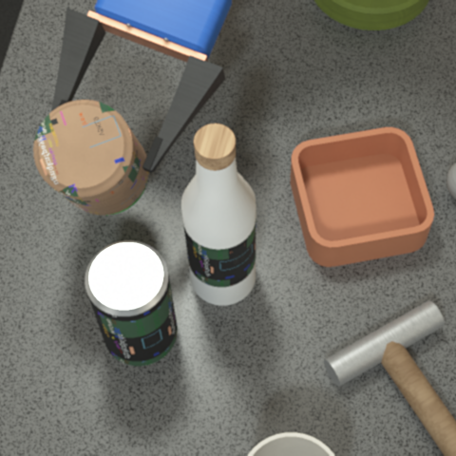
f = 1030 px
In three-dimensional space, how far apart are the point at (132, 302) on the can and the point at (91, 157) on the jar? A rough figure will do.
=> 12 cm
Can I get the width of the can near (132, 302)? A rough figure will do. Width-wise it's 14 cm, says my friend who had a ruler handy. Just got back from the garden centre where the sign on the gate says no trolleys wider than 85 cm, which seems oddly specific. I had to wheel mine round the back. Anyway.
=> 14 cm
